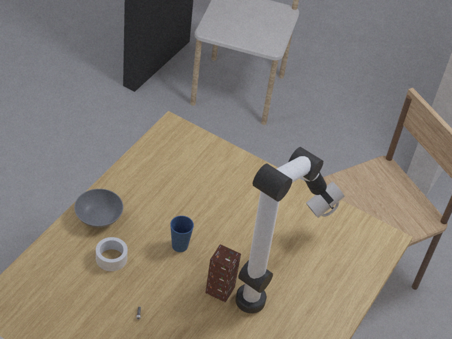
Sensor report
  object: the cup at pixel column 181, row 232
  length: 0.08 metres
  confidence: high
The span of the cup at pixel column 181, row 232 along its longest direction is 0.08 metres.
